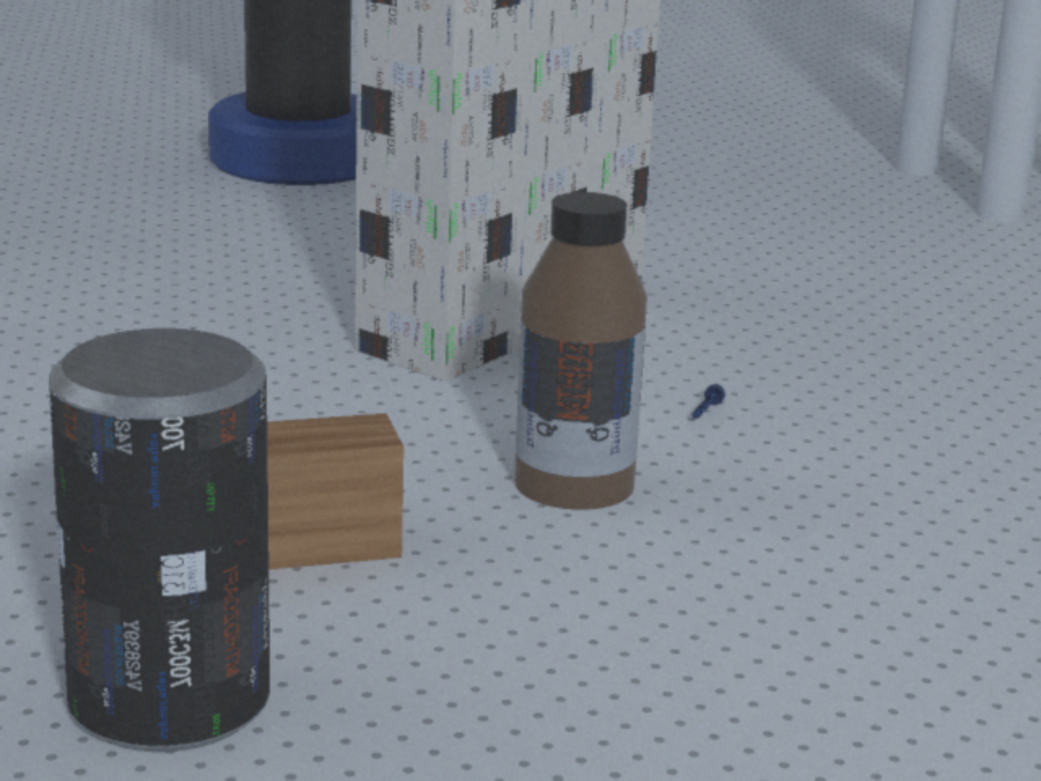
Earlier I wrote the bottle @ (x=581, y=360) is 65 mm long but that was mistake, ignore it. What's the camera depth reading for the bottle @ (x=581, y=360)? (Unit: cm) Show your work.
Physical size ≈ 12.8 cm
Edge pixels: (572, 509), (590, 192)
Size in the image = √((590 − 572)² + (509 − 192)²) = 318 px
Focal length ≈ 1950 px
Depth = focal length × physical size / size in the image = 1950 × 12.8 / 318 = 78.5 cm
